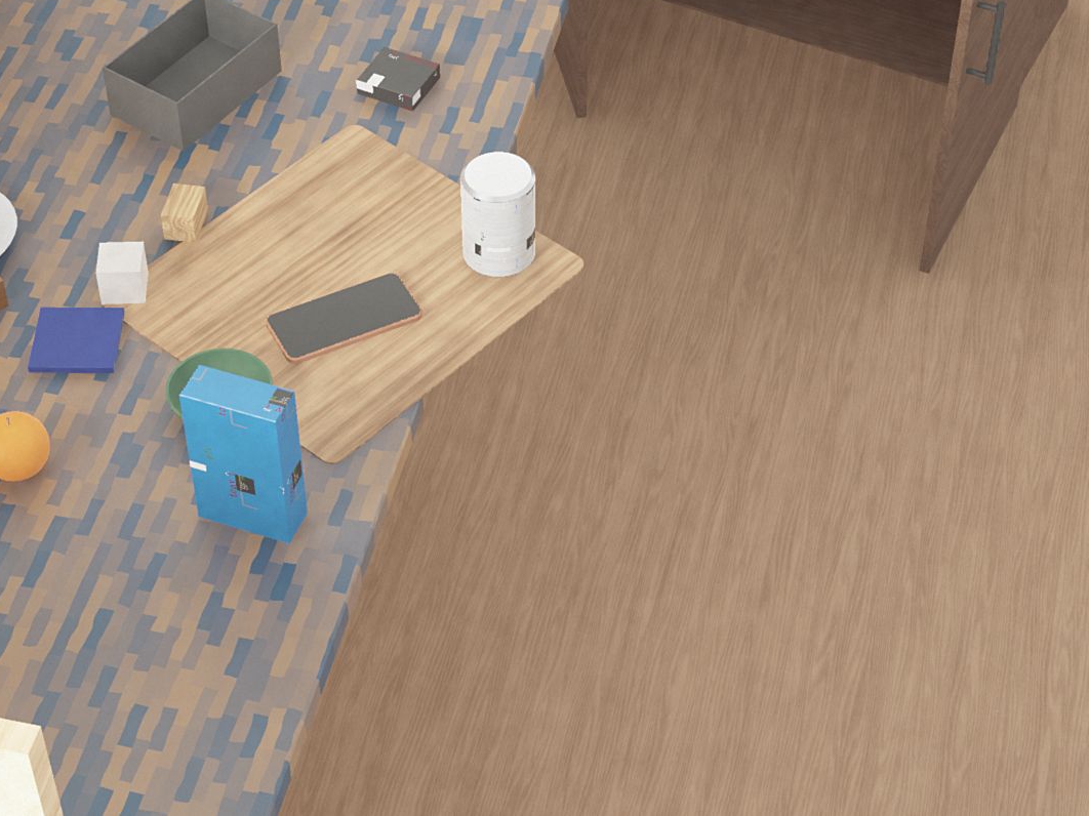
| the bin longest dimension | 0.19 m |
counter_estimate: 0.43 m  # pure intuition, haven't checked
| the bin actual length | 0.19 m |
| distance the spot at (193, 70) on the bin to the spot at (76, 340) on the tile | 0.43 m |
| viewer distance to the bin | 2.69 m |
